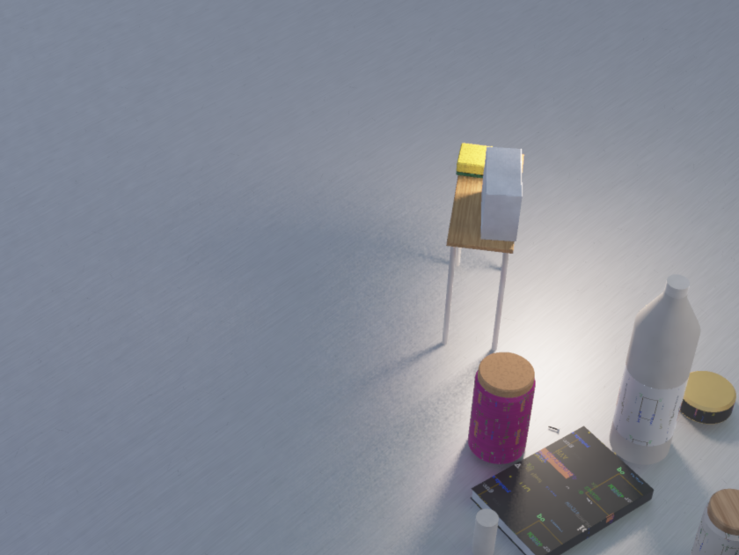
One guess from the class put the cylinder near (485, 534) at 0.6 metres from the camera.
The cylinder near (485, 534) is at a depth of 1.7 metres.
